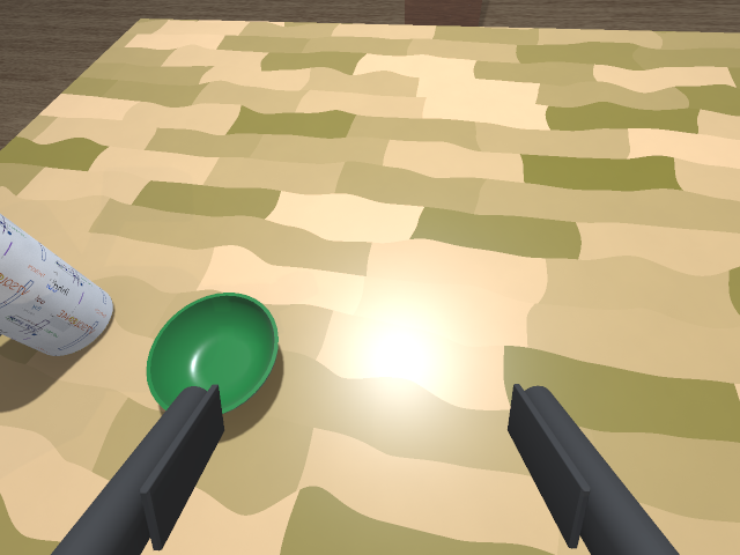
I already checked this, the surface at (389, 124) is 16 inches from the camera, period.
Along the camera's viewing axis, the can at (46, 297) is 10 inches out.
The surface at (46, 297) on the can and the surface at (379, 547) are 10 inches apart.
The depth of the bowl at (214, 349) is 11 inches.
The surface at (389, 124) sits 16 inches from the camera.
